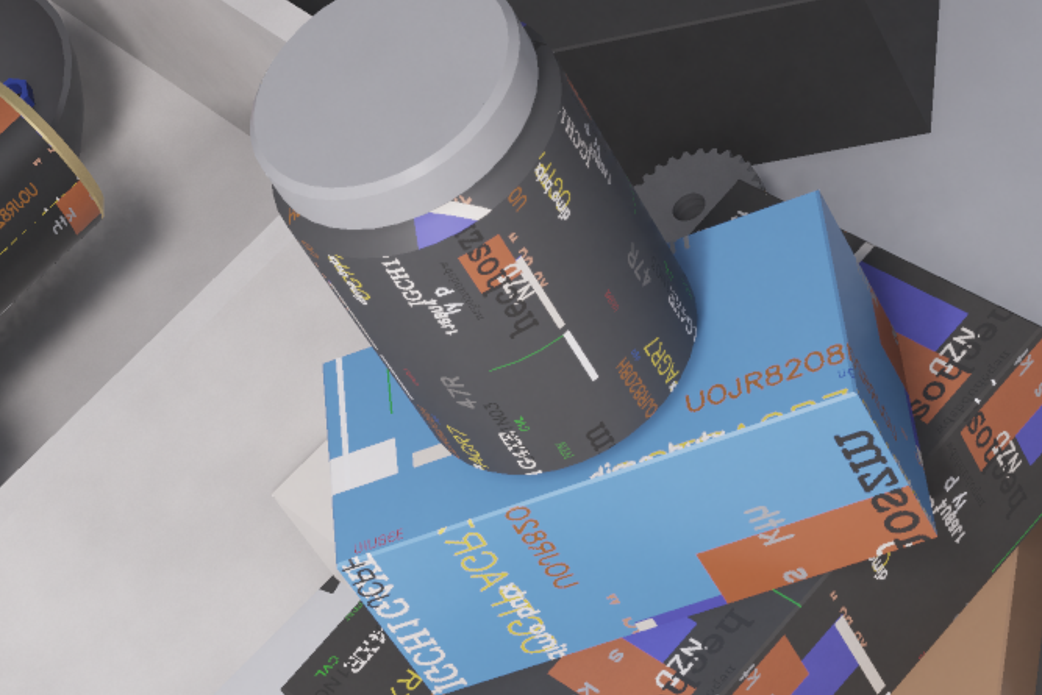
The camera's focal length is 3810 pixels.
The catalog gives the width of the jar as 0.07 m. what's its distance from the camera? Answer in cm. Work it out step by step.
Physical span = 7.0 cm, as given
Opposite edges: (345, 308), (601, 138)
Span in the image = √((601 − 345)² + (308 − 138)²) = 307 px
Depth = focal length × physical span / span in the image = 3810 × 7.0 / 307 = 86.9 cm
